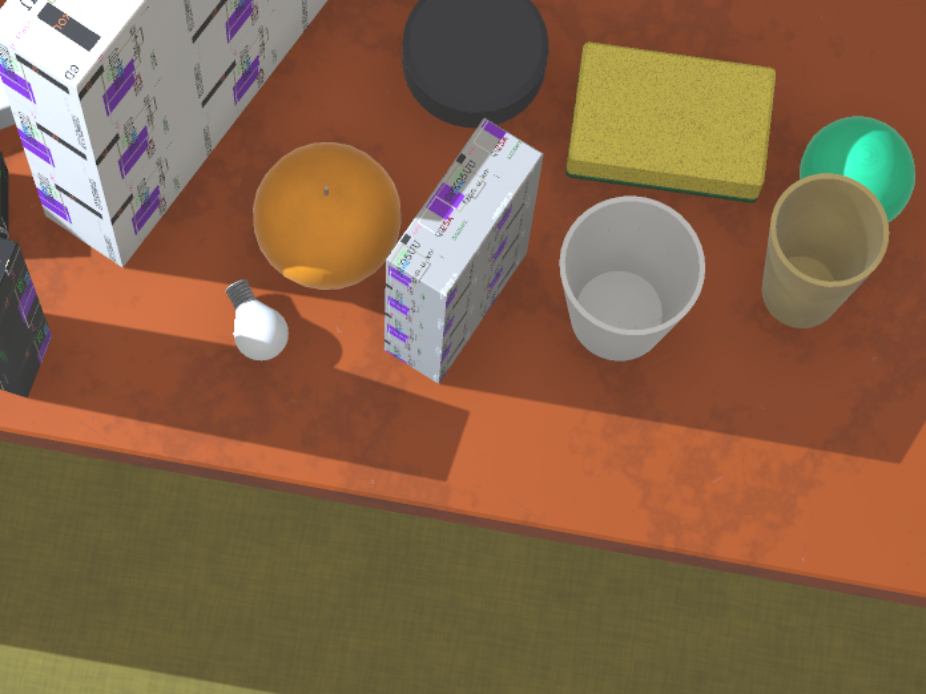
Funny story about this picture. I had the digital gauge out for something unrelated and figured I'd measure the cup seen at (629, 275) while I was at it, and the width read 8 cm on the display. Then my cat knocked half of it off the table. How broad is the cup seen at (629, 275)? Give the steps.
Actual size = 8.0 cm, as given
There's nothing to calculate: the width is 8.0 cm.
